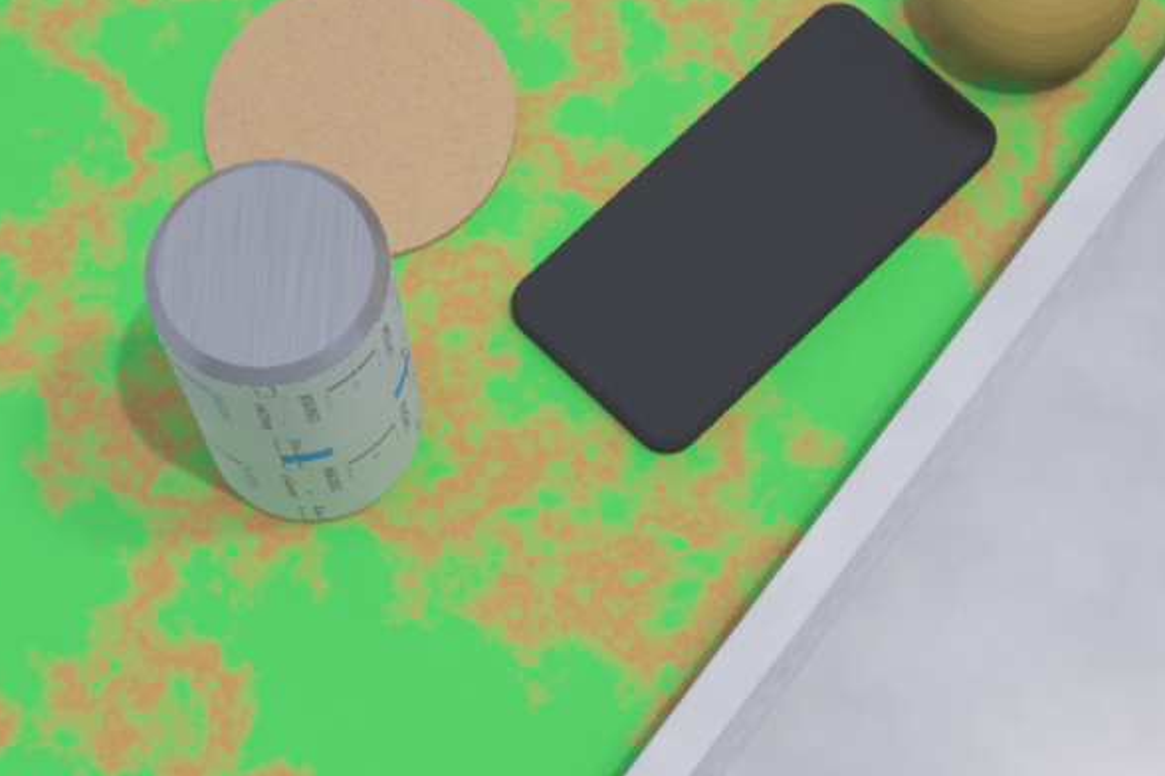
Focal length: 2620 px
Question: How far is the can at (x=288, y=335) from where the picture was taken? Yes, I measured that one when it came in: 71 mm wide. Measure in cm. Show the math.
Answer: Real span = 7.1 cm (as stated)
Endpoints: (172, 366), (402, 315)
Apparent span = sqrt((402 - 172)^2 + (366 - 315)^2) = 236 px
Depth = focal length * real span / apparent span = 2620 * 7.1 / 236 = 78.8 cm
